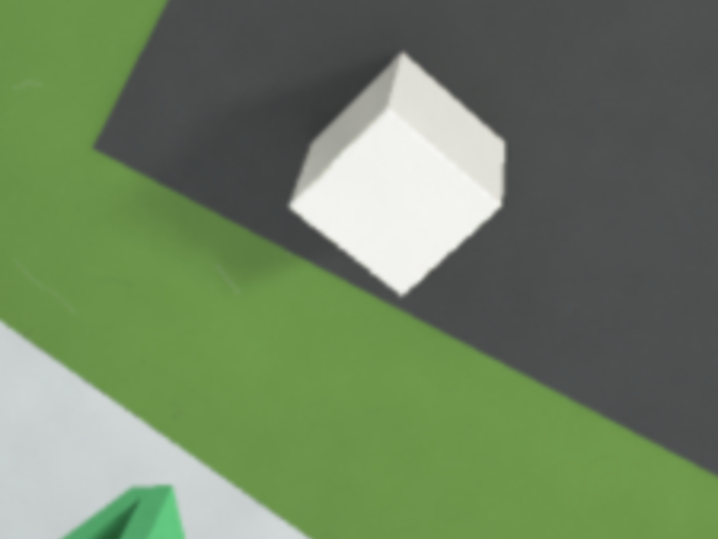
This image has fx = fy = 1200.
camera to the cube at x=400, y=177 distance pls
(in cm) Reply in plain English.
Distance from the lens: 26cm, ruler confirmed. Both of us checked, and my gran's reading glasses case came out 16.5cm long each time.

That's 26cm.

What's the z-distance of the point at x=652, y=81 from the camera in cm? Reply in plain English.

27.5cm.

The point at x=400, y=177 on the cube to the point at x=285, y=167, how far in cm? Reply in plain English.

Straight line: 4.8cm.

